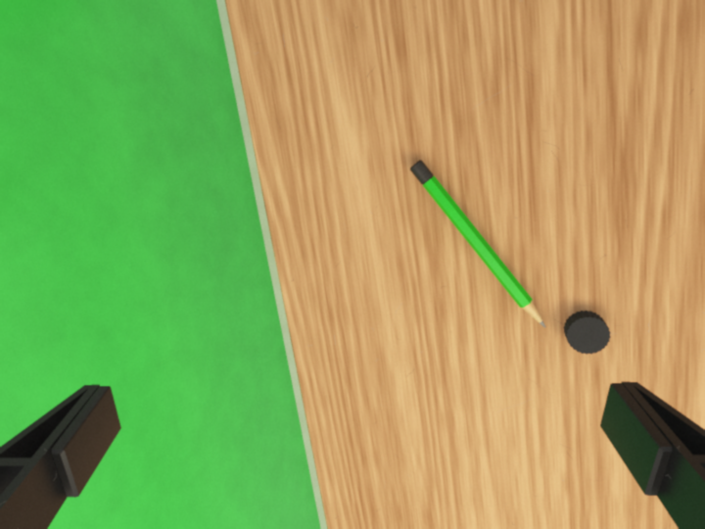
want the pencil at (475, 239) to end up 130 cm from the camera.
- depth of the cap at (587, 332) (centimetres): 34
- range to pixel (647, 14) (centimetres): 29
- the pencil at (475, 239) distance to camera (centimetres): 34
